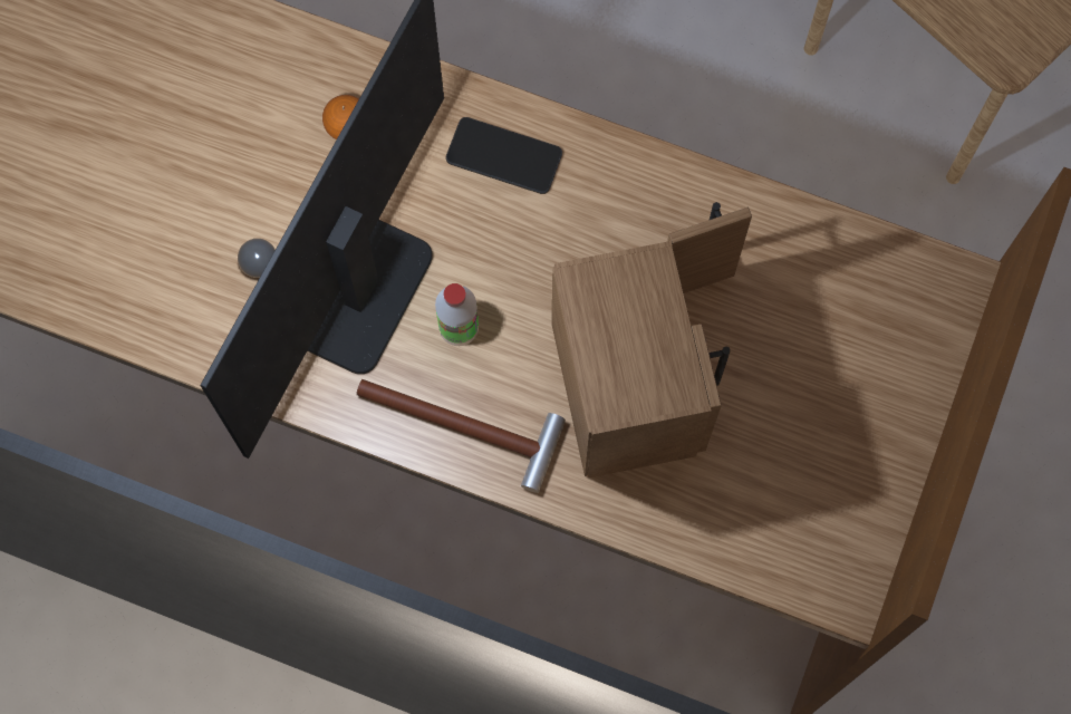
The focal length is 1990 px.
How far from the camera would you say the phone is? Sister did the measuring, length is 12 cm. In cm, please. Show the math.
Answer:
Real size = 12.0 cm (as stated)
Opposite edges: (452, 138), (554, 171)
Size in the image = √((554 − 452)² + (171 − 138)²) = 107 px
Depth = focal length × real size ÷ size in the image = 1990 × 12.0 ÷ 107 = 223.2 cm
